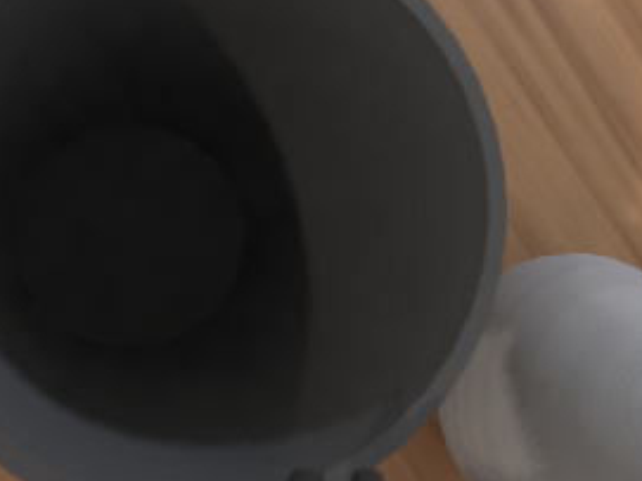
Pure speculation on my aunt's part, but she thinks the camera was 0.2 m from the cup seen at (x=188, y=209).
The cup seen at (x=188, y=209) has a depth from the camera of 0.23 m.
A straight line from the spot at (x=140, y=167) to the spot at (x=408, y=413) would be 0.118 m long.
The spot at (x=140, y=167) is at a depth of 0.227 m.
